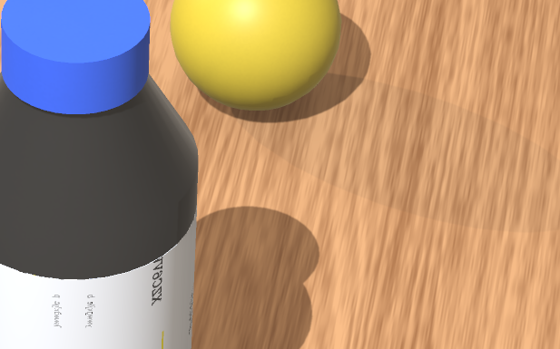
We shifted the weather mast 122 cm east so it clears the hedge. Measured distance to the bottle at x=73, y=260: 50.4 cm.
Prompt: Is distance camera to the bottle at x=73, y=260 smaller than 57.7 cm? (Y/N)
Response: Y

